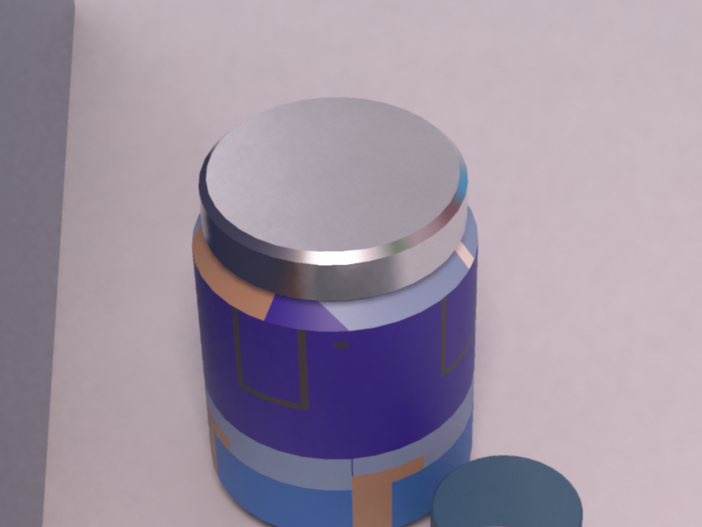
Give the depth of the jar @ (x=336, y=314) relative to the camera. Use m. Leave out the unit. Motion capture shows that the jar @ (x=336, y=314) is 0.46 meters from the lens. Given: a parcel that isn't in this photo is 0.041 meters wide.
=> 0.46
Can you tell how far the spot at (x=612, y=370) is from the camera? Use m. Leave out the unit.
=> 0.56
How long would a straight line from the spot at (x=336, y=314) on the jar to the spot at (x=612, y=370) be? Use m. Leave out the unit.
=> 0.128
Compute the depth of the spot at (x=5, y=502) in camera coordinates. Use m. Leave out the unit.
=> 0.451
